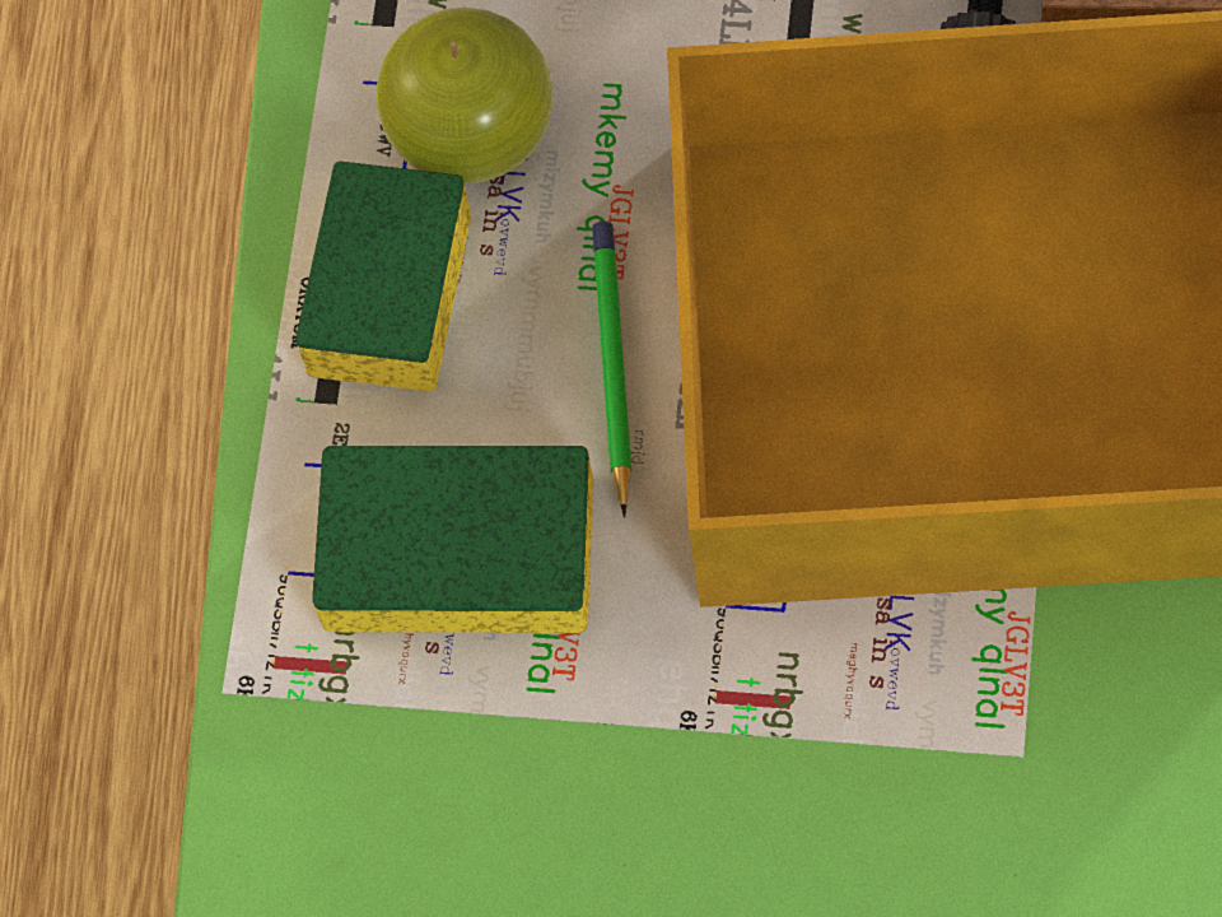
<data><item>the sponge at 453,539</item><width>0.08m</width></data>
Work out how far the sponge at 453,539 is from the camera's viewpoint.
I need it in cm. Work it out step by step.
Physical size = 8.0 cm (as stated)
Endpoints: (452, 446), (452, 632)
Apparent size = 632 − 446 = 186 px
Focal length ≈ 4150 px
Distance from the camera = focal length × physical size ÷ apparent size = 4150 × 8.0 ÷ 186 = 178.5 cm
